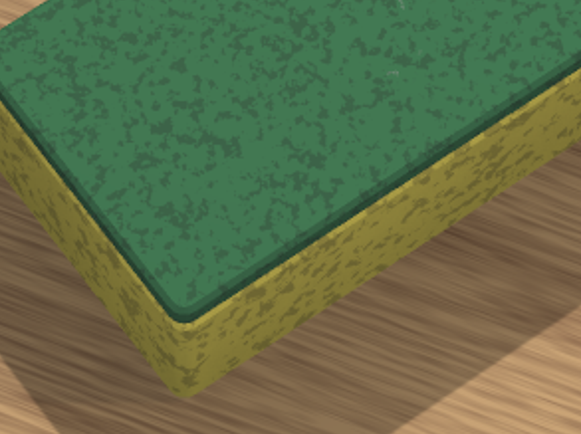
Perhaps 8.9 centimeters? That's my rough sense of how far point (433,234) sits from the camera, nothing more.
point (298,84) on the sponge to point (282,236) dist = 3.1 centimeters
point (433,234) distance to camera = 79 centimeters
